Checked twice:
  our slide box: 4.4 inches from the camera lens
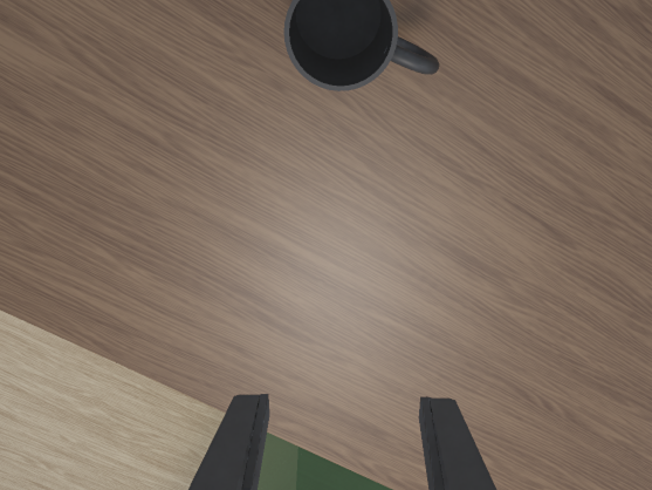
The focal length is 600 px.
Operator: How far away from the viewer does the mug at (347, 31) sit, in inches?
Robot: 16.6 inches
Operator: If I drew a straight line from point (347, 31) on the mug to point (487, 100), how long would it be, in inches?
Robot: 4.6 inches
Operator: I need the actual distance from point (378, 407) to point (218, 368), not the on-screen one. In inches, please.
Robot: 6.2 inches
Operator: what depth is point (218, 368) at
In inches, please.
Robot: 22.3 inches
